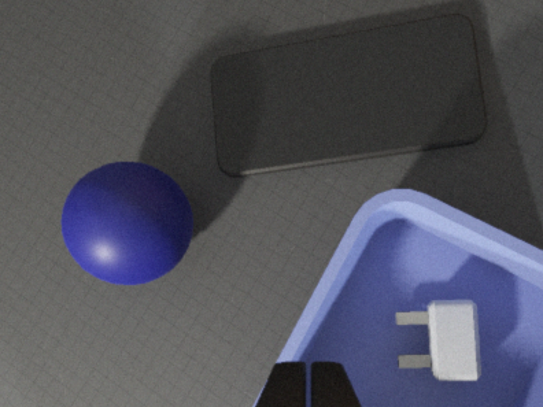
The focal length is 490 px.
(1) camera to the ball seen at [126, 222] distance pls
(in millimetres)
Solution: 238
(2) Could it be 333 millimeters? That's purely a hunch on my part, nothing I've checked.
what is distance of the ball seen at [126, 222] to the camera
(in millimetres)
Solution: 238
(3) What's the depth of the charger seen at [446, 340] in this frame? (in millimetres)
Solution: 229
